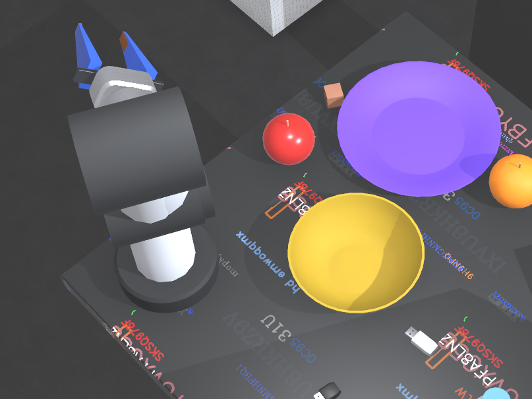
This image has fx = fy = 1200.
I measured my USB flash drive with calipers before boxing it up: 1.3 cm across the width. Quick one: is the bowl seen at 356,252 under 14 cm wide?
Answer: nope
